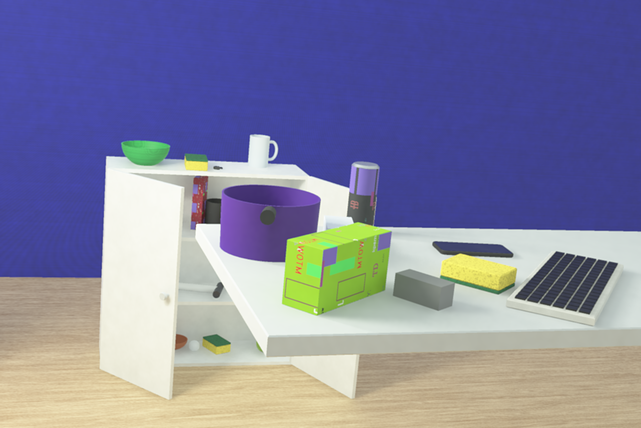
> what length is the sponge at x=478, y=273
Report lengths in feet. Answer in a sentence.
The longest visible dimension of the sponge at x=478, y=273 is 0.4 feet.
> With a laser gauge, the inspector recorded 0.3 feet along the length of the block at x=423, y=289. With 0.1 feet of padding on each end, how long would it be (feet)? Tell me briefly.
That would be 0.5 feet.
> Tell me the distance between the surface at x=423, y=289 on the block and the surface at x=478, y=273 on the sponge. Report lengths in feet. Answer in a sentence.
The 3D distance between the surface at x=423, y=289 on the block and the surface at x=478, y=273 on the sponge comes to 0.5 feet.
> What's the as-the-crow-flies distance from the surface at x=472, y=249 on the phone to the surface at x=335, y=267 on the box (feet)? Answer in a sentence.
In the real scene, the surface at x=472, y=249 on the phone and the surface at x=335, y=267 on the box are separated by 1.6 feet, point to point.
